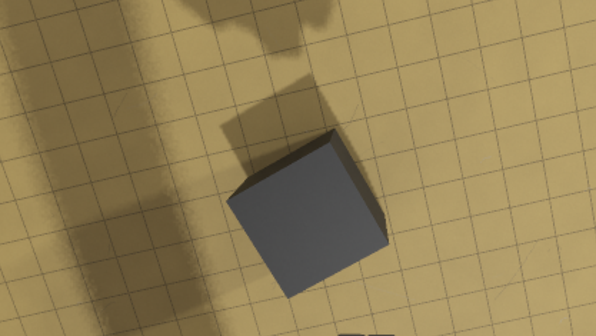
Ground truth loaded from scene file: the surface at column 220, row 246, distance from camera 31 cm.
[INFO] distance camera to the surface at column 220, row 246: 31 cm
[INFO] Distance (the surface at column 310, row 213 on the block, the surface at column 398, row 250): 7.1 cm
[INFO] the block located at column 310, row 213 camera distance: 25.1 cm
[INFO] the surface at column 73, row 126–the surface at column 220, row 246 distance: 9 cm
